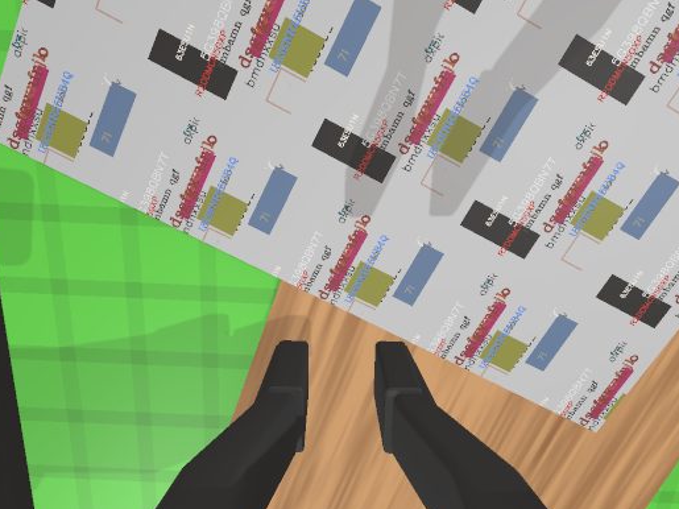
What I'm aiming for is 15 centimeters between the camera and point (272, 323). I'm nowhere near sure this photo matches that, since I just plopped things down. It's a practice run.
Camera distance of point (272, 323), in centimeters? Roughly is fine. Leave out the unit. 18
